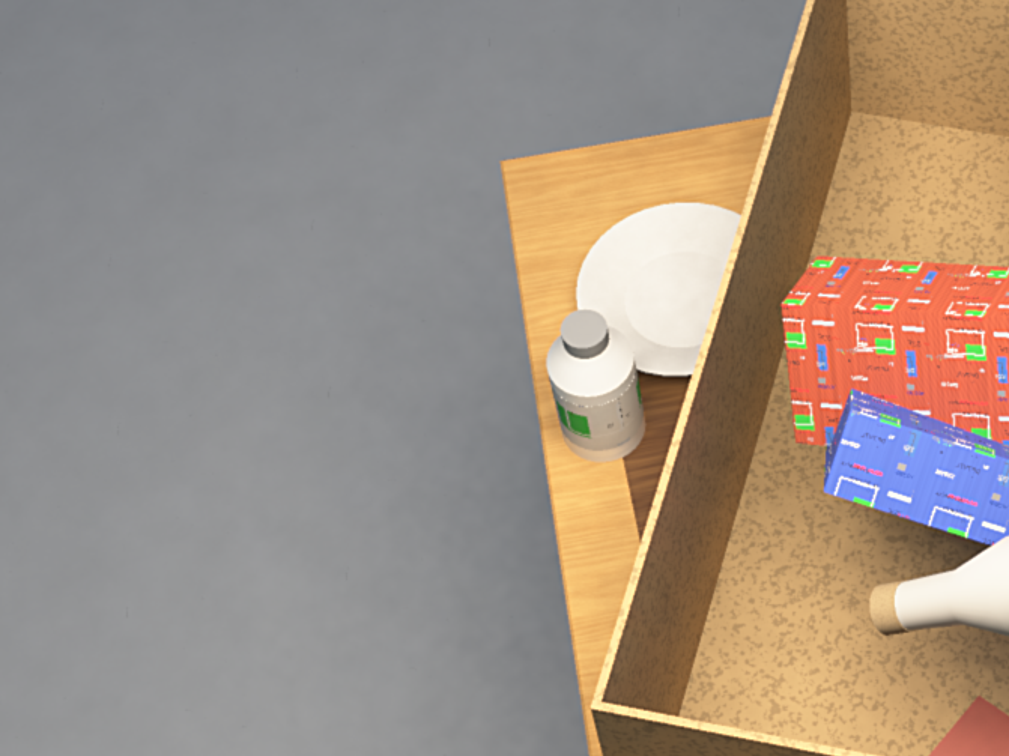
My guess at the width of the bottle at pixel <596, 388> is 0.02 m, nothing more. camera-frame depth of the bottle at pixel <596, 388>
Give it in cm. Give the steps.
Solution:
Actual span ≈ 5.4 cm
Edge pixels: (553, 393), (636, 377)
Apparent span = √((636 − 553)² + (393 − 377)²) = 85 px
Focal length ≈ 2650 px
Distance = focal length × actual span ÷ apparent span = 2650 × 5.4 ÷ 85 = 168.4 cm
